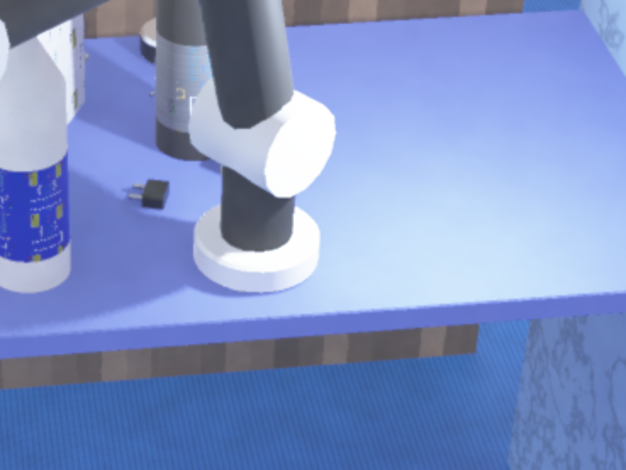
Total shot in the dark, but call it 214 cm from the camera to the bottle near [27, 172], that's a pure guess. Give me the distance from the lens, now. ~184 cm.
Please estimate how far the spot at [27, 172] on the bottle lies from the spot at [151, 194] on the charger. ~24 cm.
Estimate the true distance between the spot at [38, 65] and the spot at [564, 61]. ~83 cm.
